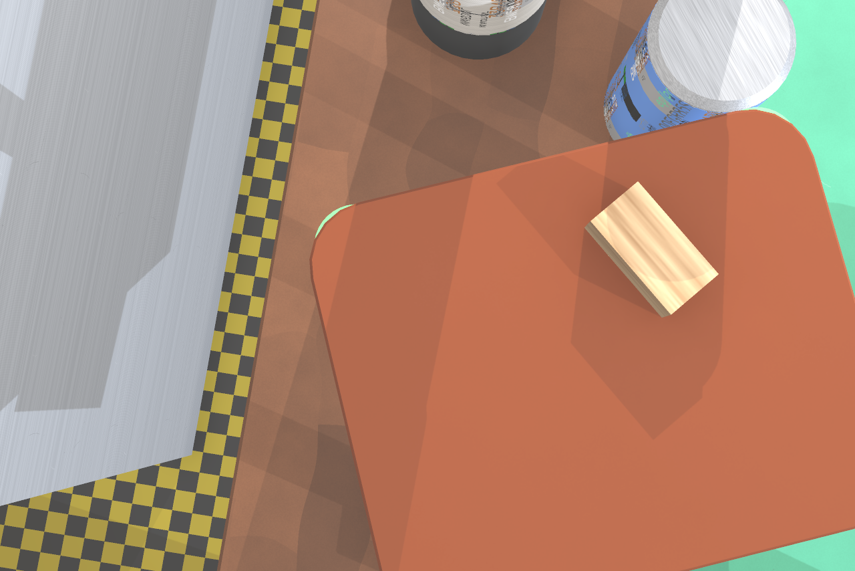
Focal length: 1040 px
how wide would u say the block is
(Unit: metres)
I'd say 0.023 m.
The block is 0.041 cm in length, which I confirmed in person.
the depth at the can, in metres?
Roughly 0.454 m.
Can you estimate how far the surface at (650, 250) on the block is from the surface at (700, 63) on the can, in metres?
Approximately 0.144 m.
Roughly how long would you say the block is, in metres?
It looks closer to 0.041 m, so I'd double-check that 0.041 cm.
